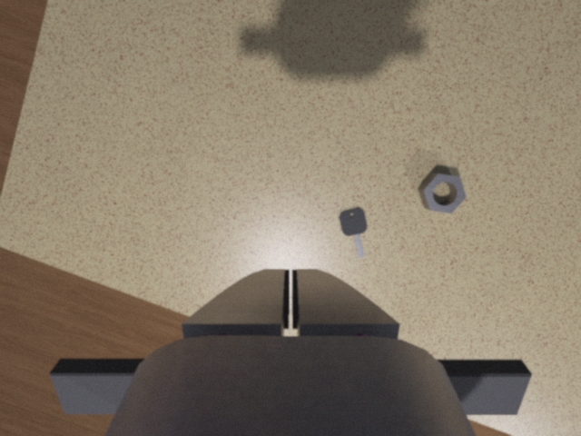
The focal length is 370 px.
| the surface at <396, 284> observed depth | 16.4 inches |
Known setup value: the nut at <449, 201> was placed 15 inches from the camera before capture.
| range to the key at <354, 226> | 15.6 inches |
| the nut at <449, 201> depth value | 15 inches |
